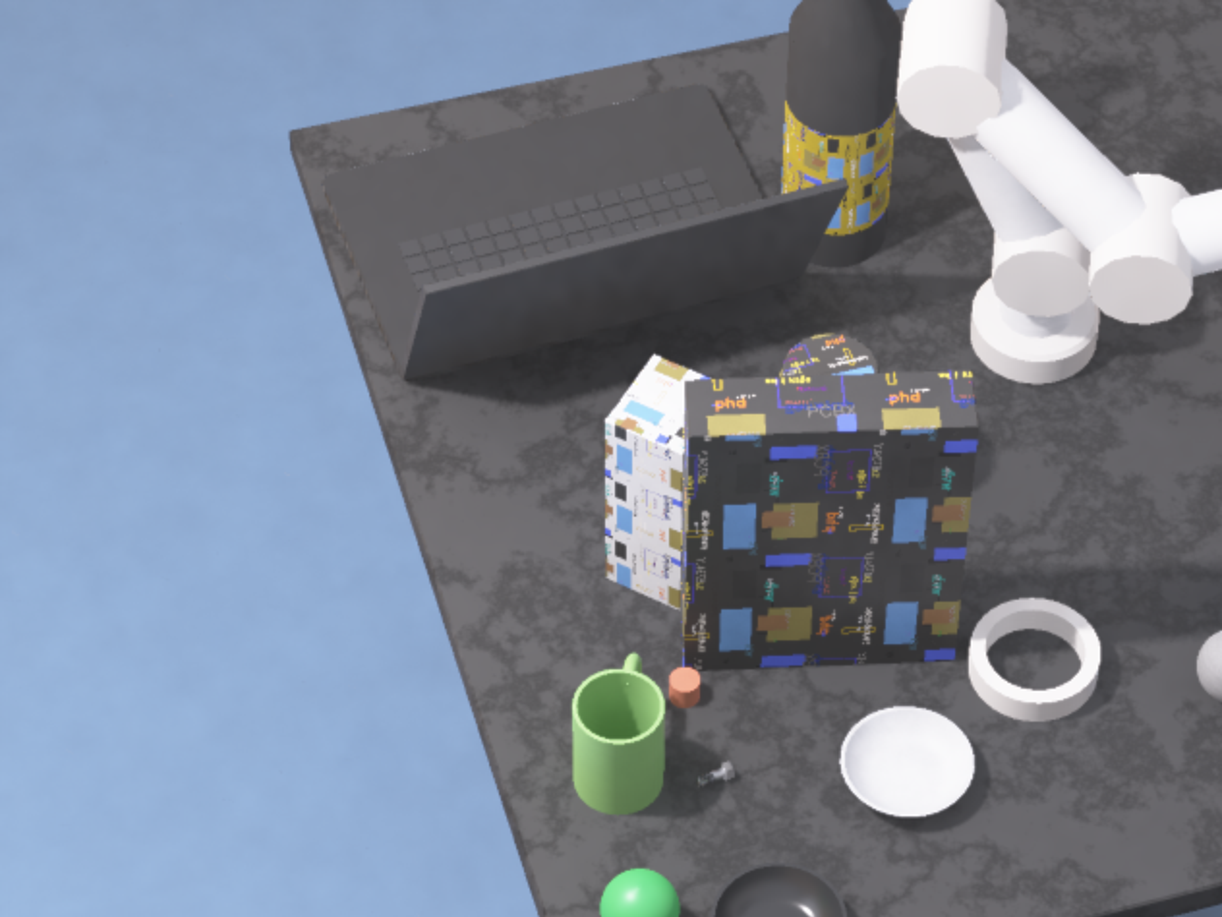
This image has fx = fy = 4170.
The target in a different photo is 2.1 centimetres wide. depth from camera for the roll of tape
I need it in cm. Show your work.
Actual size ≈ 9.8 cm
Edges: (969, 659), (1099, 659)
Size in the image = 1099 - 969 = 130 px
Depth = focal length × actual size / size in the image = 4170 × 9.8 / 130 = 314.4 cm
